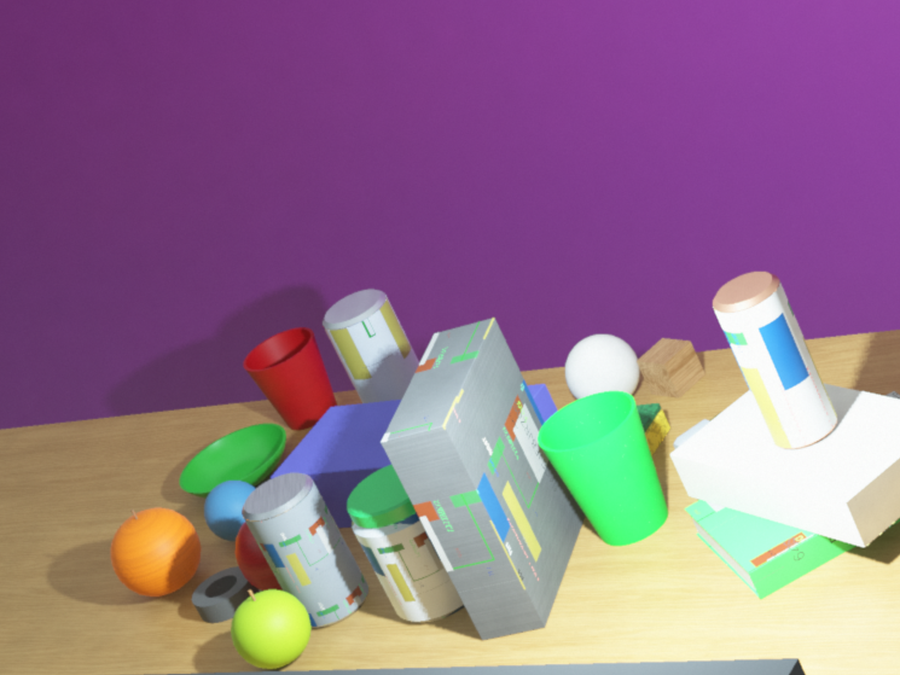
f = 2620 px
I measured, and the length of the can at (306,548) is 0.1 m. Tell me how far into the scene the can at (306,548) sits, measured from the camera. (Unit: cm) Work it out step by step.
Actual span ≈ 10.0 cm (from the question)
Edges: (268, 480), (344, 619)
Apparent span = sqrt((344 - 268)^2 + (619 - 480)^2) = 158 px
Depth = focal length * actual span / apparent span = 2620 * 10.0 / 158 = 165.8 cm
